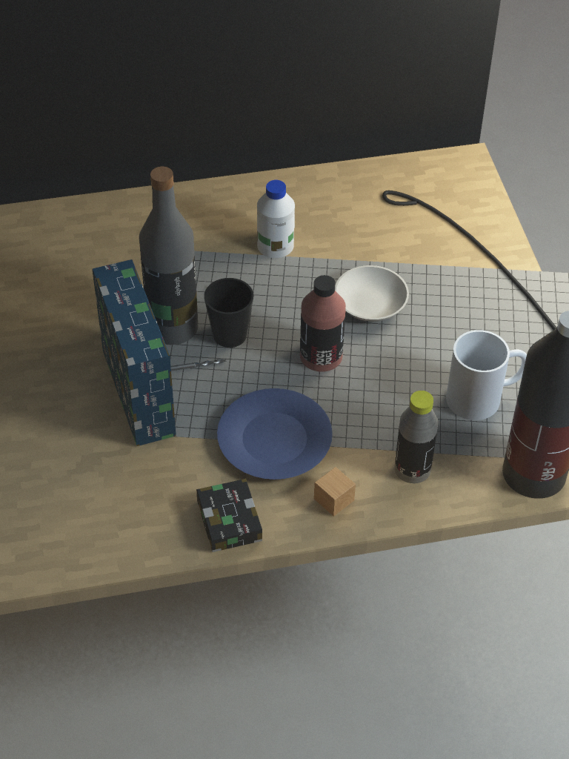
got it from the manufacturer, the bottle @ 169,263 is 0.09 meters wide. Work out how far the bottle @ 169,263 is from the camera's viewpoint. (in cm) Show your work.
Real span ≈ 9.0 cm, as given
Edge pixels: (141, 257), (194, 254)
Span in pixels = √((194 − 141)² + (257 − 254)²) = 53 px
Focal length ≈ 1420 px
Depth = focal length × real span / span in pixels = 1420 × 9.0 / 53 = 241.1 cm
